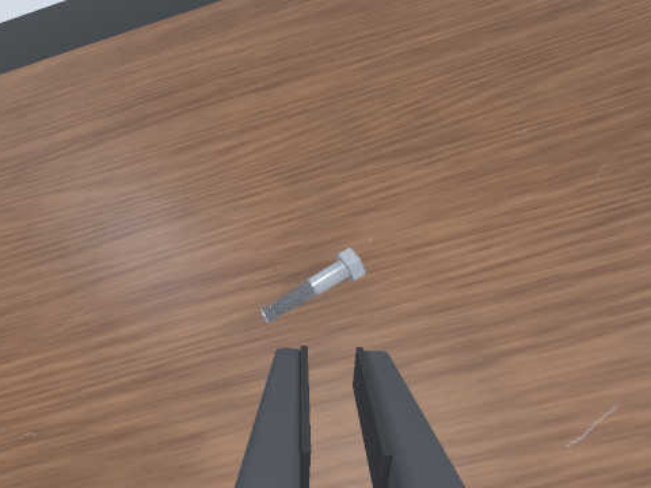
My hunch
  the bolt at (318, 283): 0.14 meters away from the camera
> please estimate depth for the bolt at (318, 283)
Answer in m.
Roughly 0.13 meters.
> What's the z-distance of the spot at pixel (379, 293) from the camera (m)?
Roughly 0.14 meters.
